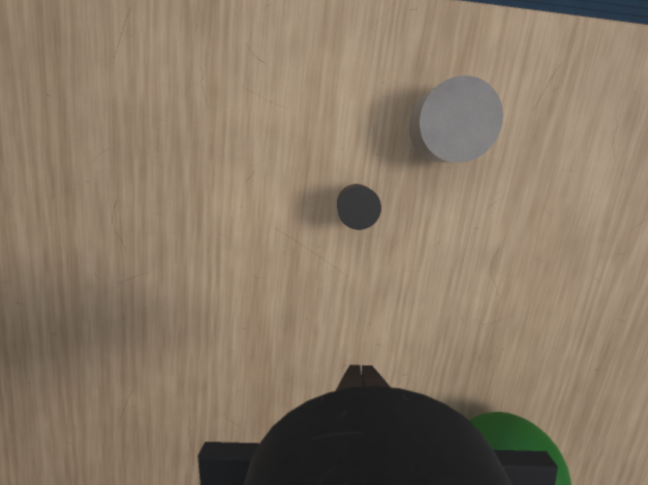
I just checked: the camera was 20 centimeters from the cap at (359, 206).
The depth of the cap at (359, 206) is 20 centimeters.
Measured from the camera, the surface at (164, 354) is 25.1 centimeters away.
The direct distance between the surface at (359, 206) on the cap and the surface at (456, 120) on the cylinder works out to 6.9 centimeters.
